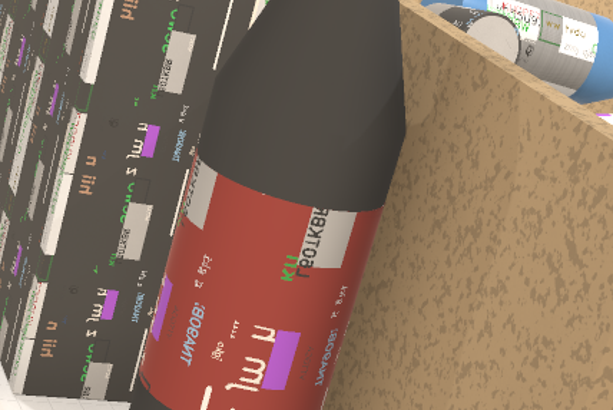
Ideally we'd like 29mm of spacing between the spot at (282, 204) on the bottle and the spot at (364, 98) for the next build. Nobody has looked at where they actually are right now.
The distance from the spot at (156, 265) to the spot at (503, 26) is 245mm.
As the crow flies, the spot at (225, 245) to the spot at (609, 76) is 419mm.
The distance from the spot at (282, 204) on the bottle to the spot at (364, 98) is 39mm.
